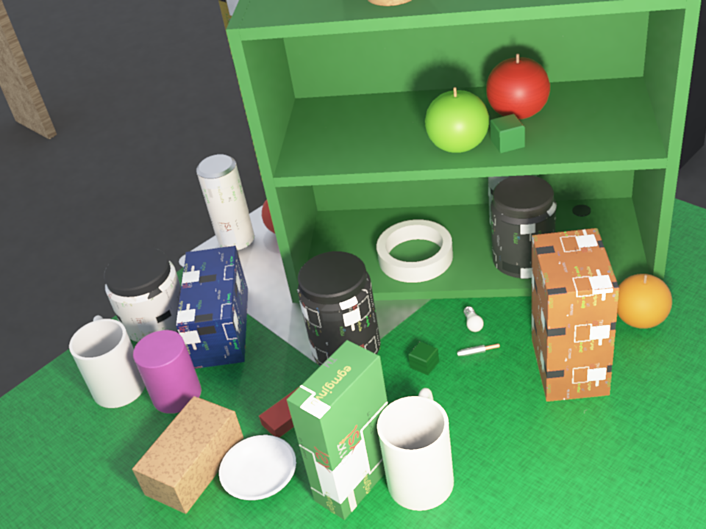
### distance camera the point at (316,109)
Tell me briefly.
Roughly 112.9 cm.

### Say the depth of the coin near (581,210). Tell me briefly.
119.9 cm, roughly.

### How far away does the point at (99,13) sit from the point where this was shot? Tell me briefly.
Approximately 425.2 cm.

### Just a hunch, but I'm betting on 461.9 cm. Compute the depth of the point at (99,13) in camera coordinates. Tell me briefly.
425.2 cm or so.

